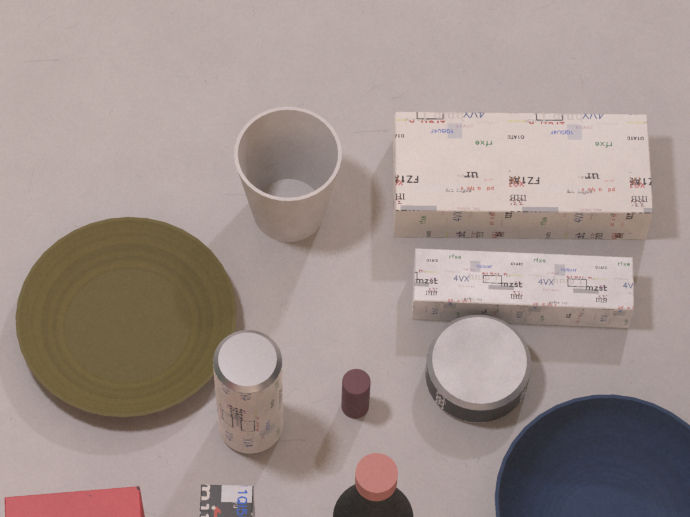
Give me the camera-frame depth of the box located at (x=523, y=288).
1.96 m.
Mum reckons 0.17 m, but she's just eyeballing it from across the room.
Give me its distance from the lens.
1.96 m.
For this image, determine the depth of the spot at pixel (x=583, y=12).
2.12 m.
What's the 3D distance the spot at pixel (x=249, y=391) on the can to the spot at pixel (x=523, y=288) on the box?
0.28 m.
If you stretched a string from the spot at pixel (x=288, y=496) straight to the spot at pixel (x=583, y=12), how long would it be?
0.53 m.
